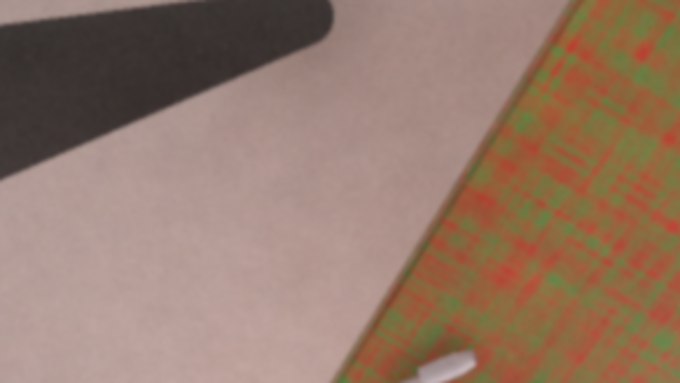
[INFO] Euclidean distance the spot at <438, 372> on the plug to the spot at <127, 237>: 1.16 m
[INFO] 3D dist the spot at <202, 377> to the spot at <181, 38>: 0.938 m
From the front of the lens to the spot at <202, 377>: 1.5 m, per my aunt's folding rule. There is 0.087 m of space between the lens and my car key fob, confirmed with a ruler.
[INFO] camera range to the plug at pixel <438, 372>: 0.321 m
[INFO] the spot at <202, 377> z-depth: 1.5 m
